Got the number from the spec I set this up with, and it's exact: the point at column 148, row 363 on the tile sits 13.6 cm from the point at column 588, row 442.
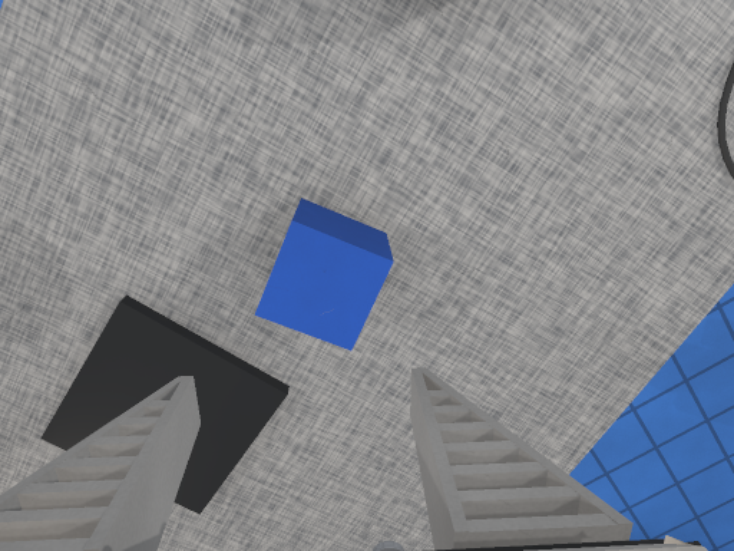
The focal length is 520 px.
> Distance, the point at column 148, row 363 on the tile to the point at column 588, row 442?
13.6 cm.
